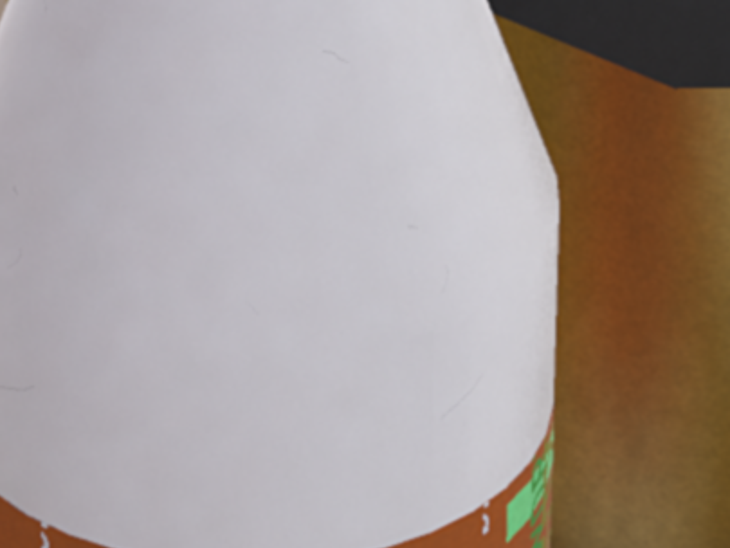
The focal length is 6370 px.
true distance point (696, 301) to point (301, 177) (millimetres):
111
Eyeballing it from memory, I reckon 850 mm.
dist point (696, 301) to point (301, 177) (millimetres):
111
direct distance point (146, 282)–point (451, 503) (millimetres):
40
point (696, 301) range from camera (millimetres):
689
